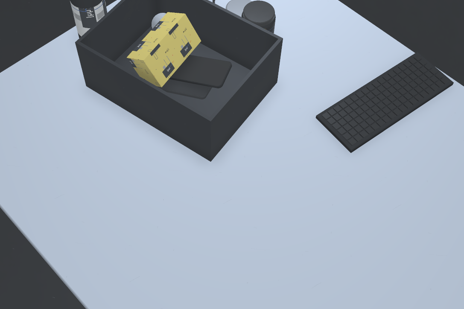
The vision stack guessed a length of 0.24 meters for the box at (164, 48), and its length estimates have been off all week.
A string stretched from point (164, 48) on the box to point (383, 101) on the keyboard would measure 0.58 meters.
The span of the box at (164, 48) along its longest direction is 0.18 meters.
